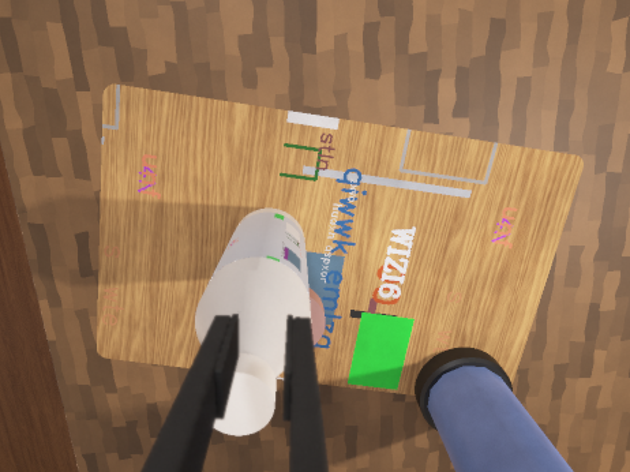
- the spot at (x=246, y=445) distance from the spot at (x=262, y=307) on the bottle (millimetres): 296
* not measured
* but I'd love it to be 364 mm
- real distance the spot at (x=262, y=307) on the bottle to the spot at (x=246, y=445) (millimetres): 296
